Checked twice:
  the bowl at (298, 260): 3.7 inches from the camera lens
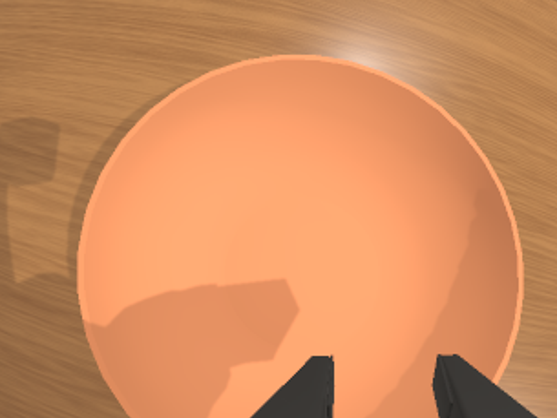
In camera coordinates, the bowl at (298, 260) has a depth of 3.7 inches.
